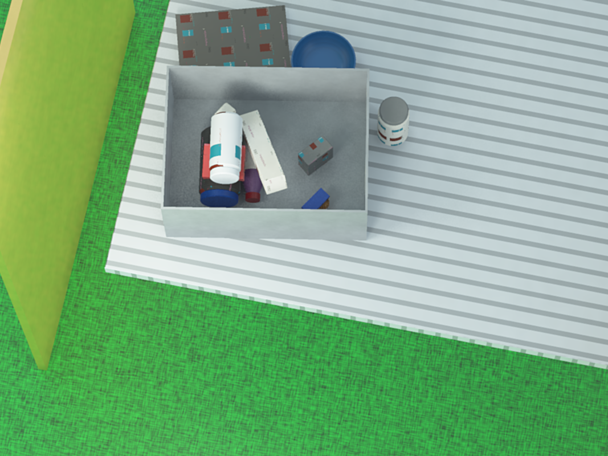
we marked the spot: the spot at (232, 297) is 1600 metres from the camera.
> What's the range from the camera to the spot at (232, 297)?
It looks closer to 6.02 metres, so I'd double-check that 1600 metres.
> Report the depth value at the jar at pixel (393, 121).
about 5.09 metres
